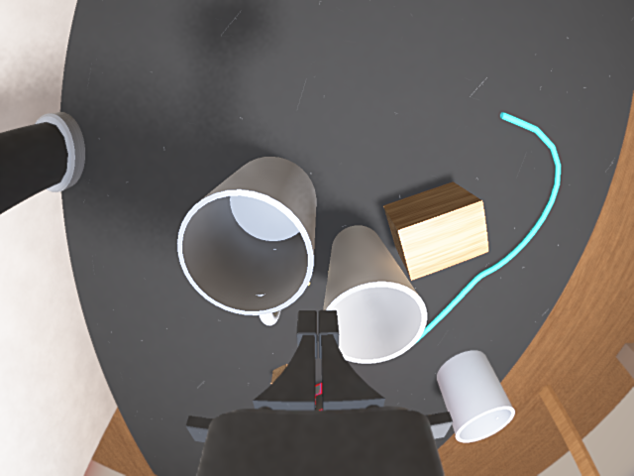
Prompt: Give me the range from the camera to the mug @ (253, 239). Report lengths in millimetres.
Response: 273

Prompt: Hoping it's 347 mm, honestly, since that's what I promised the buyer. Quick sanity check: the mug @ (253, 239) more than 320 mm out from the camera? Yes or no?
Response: no

